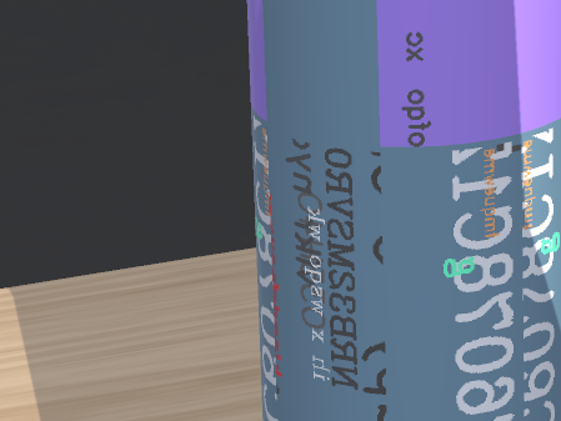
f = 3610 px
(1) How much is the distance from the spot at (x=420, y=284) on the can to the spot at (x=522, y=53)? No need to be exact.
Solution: About 4cm, straight-line.
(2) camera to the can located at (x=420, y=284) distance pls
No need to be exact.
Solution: Around 56cm.
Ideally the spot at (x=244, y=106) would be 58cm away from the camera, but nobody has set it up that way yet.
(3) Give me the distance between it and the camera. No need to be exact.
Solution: Around 347cm.
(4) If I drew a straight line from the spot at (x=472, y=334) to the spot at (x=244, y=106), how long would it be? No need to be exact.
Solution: Around 291cm, point to point.
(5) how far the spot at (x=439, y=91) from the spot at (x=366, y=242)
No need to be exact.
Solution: 3cm
